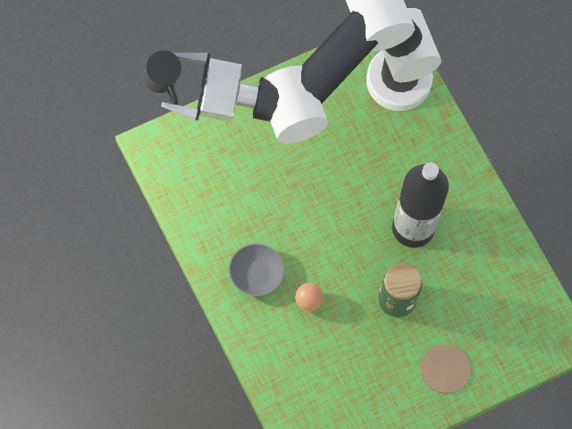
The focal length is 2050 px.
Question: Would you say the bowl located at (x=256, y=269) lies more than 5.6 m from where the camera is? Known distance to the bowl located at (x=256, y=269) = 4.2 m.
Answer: no

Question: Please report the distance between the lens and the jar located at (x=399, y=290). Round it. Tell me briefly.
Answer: That's 4.1 m.

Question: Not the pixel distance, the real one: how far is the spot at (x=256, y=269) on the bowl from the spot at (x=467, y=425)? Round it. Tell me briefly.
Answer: I get 1.1 m.

